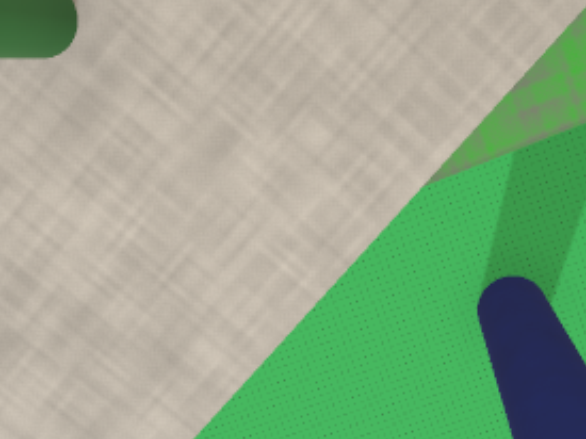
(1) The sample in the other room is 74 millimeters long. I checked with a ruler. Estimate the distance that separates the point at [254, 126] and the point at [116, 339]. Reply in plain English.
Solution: Straight-line distance, the point at [254, 126] to the point at [116, 339]: 115 millimeters.
